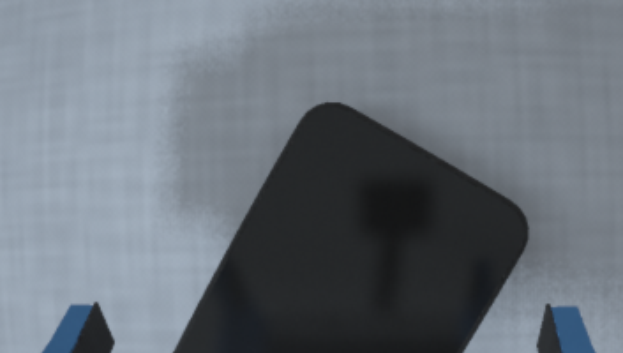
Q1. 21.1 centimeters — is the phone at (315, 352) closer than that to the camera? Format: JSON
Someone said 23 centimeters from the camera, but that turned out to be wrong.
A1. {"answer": true}

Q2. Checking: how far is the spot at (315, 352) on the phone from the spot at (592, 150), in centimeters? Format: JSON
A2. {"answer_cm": 10.5}

